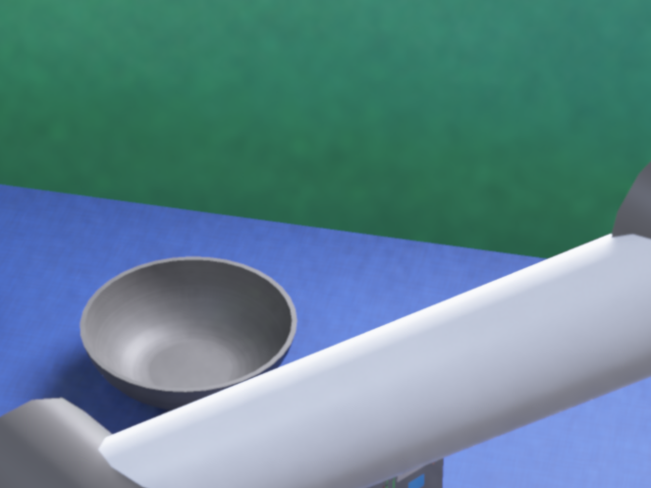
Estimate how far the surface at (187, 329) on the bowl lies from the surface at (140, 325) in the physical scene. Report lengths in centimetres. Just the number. 3
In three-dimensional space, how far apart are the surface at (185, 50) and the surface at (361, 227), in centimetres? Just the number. 18.2
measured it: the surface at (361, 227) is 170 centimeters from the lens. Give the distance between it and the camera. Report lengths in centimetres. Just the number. 170
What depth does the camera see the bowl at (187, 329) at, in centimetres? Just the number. 149.1
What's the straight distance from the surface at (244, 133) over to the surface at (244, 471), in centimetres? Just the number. 84.2
